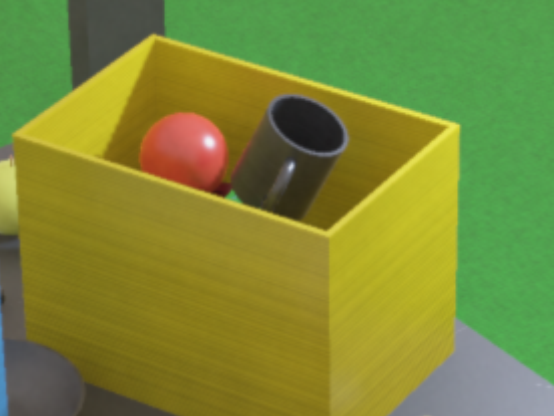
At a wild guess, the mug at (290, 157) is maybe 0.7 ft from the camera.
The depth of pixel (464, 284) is 12.5 ft.
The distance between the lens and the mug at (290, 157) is 8 ft.
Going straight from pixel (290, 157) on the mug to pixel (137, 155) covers 0.8 ft.
